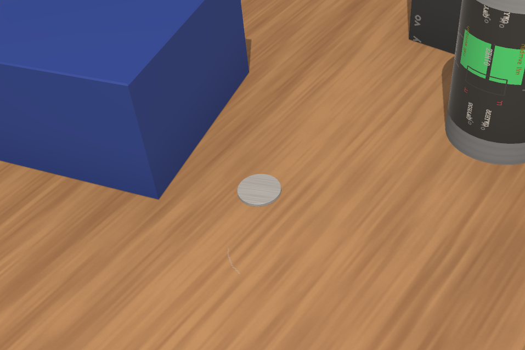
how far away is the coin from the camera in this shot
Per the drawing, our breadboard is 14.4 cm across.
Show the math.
True size ~ 2.4 cm
Edges: (237, 190), (281, 190)
Size in the image = 281 - 237 = 44 px
Focal length ~ 670 px
Depth = focal length * true size / size in the image = 670 * 2.4 / 44 = 36.5 cm
